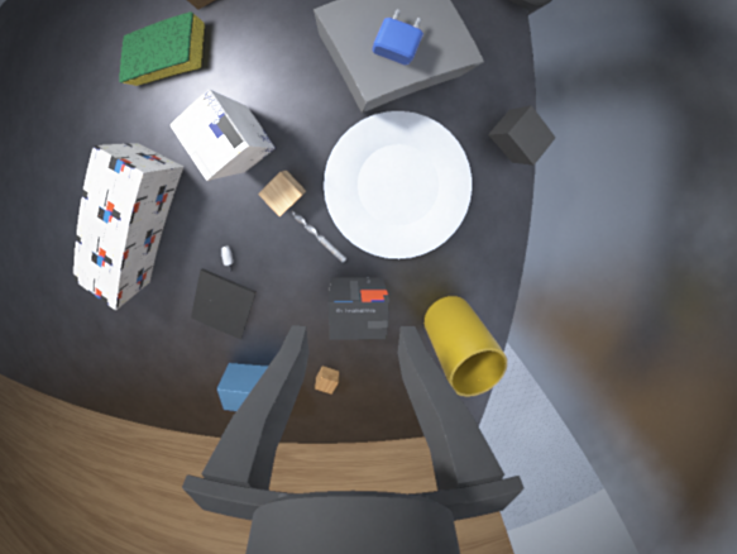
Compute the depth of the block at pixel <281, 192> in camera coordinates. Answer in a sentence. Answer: The camera sees the block at pixel <281, 192> at a depth of 0.278m.
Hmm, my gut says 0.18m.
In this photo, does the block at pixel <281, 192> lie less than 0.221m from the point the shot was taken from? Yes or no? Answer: no
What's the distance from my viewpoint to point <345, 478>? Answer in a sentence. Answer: Point <345, 478> is at a depth of 0.474m.
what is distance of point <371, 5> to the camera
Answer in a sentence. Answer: Seen from the camera, point <371, 5> lies at a depth of 0.182m.
